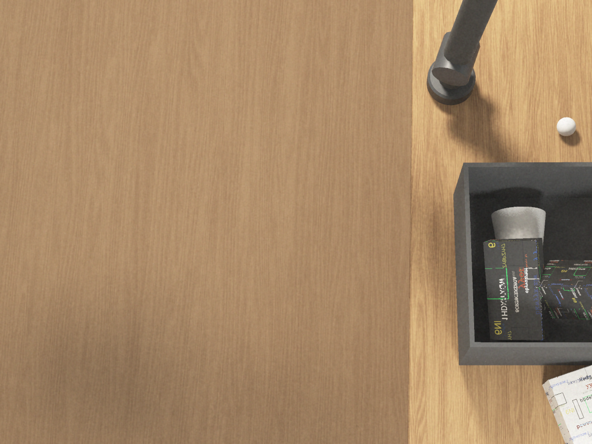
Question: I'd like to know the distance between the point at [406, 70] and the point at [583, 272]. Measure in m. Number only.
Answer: 1.25

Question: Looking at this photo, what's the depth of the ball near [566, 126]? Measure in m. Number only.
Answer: 2.05

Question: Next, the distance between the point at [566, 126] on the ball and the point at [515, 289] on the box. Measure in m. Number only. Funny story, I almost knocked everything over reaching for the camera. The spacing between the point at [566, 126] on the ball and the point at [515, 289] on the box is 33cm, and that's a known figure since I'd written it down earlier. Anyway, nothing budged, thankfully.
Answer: 0.33

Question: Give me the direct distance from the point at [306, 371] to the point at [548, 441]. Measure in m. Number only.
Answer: 0.93

